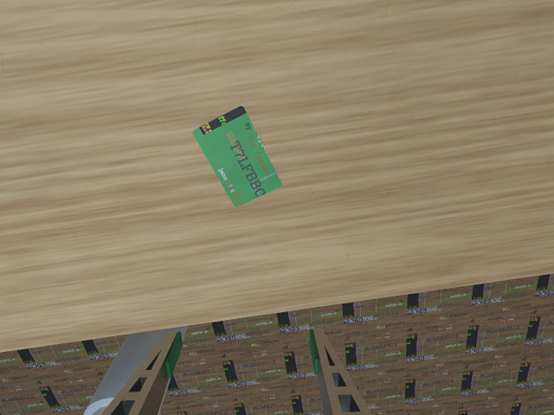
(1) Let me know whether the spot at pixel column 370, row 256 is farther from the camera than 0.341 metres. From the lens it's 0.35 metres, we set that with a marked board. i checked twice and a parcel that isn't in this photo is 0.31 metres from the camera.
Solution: Yes.
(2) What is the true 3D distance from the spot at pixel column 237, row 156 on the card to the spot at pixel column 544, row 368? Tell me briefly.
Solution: Straight line: 1.826 metres.
